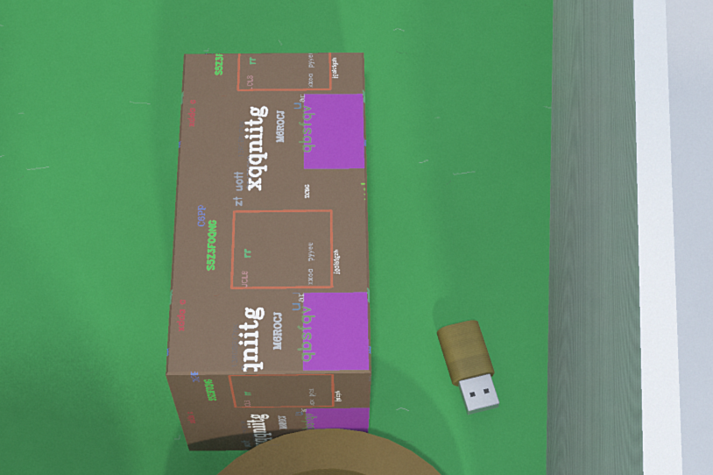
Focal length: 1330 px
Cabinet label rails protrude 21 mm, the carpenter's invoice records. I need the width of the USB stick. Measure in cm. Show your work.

Depth ≈ 48.6 cm
Edges: (450, 373), (490, 360)
Apparent size = √((490 − 450)² + (373 − 360)²) = 42 px
Actual size = depth × apparent size ÷ focal length = 48.6 × 42 ÷ 1330 = 1.5 cm
